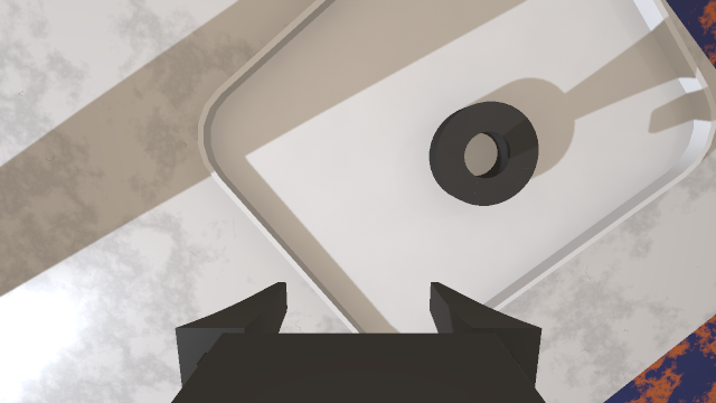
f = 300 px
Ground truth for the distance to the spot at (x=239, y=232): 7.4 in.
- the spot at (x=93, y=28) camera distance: 6.5 in
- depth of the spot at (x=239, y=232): 7.4 in
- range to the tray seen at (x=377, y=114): 6.9 in
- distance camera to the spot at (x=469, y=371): 2.2 in
